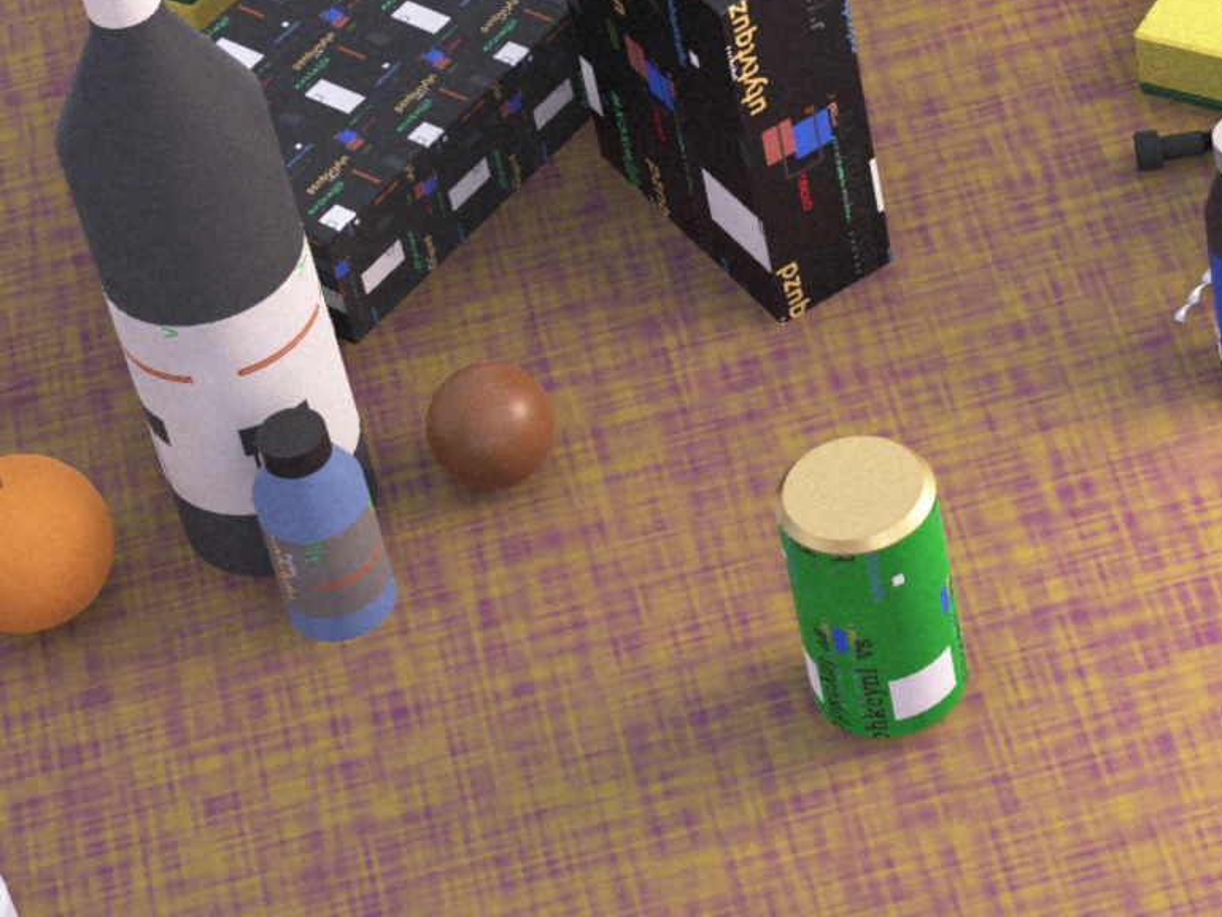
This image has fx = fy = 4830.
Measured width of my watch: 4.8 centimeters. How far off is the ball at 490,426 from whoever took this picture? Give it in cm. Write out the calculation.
True span ≈ 5.6 cm
Opposite edges: (426, 425), (553, 425)
Span in pixels = 553 - 426 = 127 px
Depth = focal length × true span / span in pixels = 4830 × 5.6 / 127 = 213.0 cm
